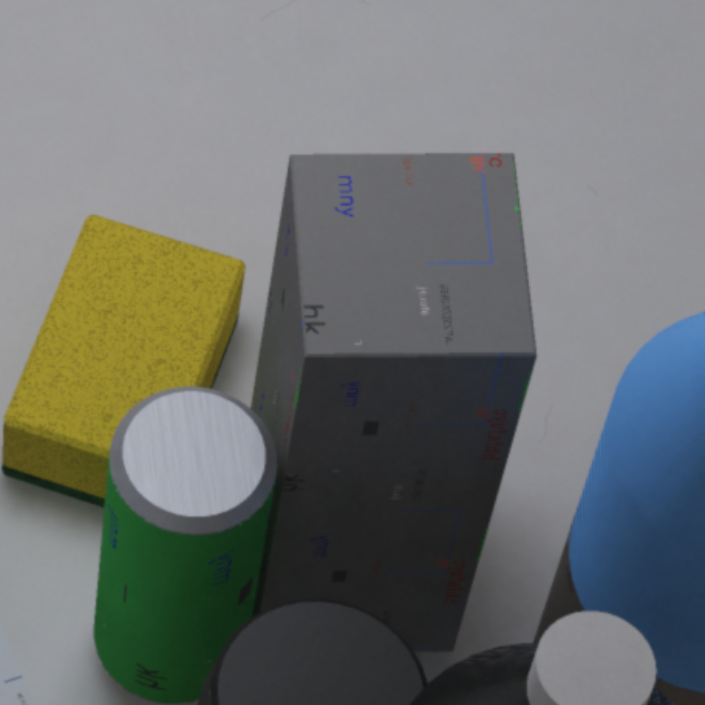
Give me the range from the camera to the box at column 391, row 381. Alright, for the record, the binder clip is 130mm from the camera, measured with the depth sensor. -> 1094mm
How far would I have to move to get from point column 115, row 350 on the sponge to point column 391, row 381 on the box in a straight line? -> 193mm
